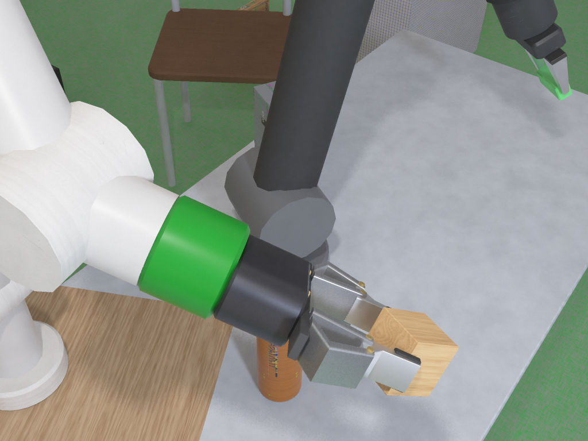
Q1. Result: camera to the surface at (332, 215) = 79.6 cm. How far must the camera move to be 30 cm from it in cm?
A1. 49.6

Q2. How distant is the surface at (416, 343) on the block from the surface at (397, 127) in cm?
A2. 76.3

